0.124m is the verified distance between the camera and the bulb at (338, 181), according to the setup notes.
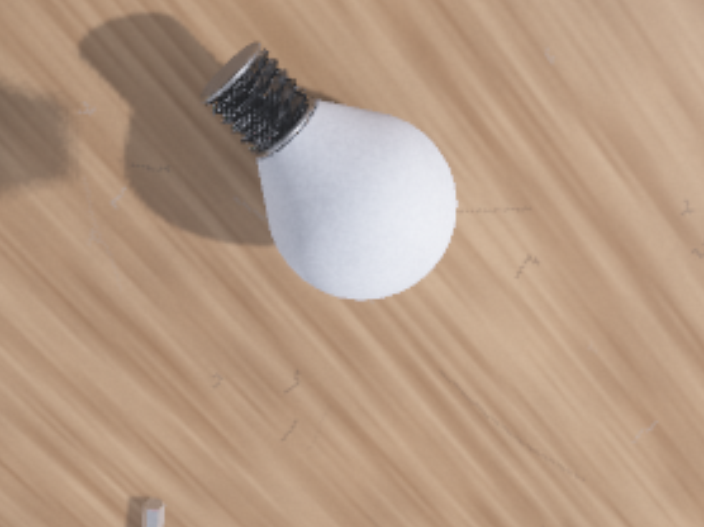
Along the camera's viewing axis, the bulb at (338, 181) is 0.124m out.
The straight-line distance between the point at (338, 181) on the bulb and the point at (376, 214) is 0.006m.
